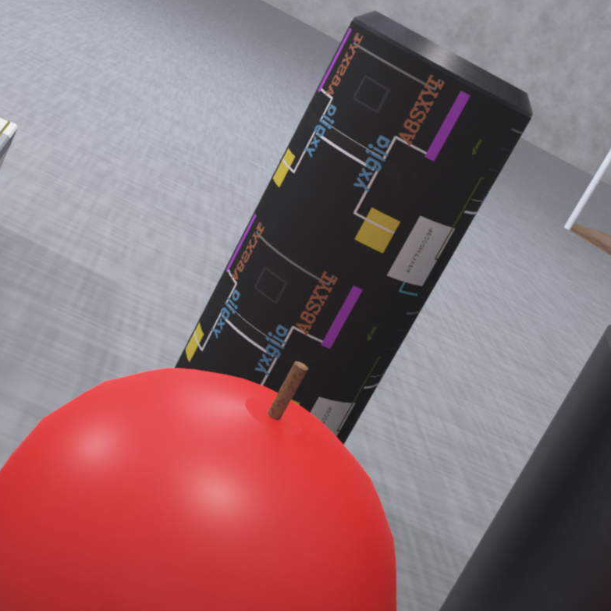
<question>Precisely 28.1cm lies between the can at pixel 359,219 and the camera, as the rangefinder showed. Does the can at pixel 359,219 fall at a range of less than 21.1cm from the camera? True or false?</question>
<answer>false</answer>
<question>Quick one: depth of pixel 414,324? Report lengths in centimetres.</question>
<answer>Along the camera's viewing axis, pixel 414,324 is 61.7cm out.</answer>
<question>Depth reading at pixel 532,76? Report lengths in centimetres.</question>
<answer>The z-distance from the camera to pixel 532,76 is 361.8cm.</answer>
